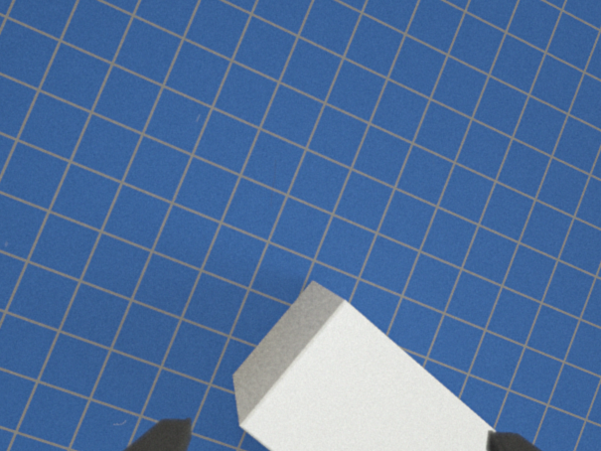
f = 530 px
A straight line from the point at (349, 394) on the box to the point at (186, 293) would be 8.1 cm long.
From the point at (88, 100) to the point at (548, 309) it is 21.6 cm.
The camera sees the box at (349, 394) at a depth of 16.8 cm.
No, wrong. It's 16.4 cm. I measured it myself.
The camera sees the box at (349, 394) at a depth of 16.4 cm.
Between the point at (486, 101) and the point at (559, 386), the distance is 13 cm.
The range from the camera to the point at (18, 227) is 19.7 cm.
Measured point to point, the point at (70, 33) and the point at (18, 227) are 7.6 cm apart.
